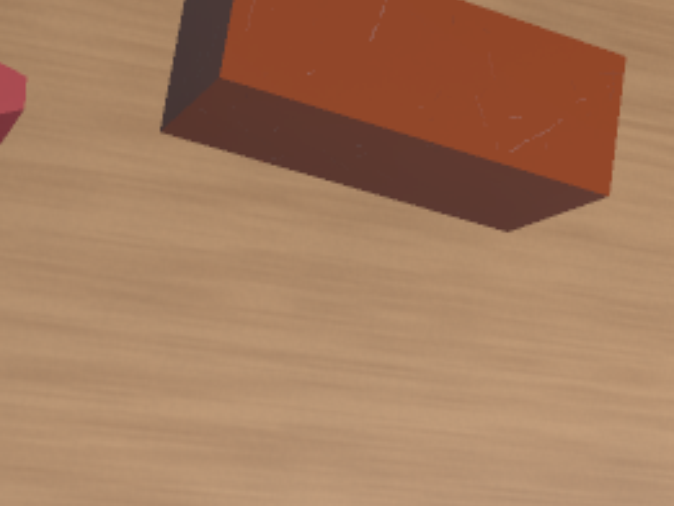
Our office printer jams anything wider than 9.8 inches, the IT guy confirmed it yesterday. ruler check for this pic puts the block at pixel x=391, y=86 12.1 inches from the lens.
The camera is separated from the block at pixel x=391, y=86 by 12.1 inches.
